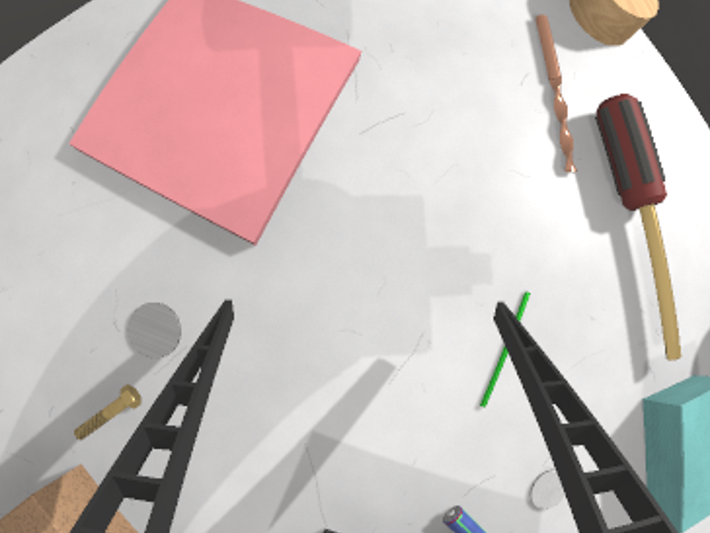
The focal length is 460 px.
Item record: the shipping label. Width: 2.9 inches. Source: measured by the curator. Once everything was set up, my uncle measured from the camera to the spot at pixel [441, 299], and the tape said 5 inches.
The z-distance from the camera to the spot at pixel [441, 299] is 5 inches.
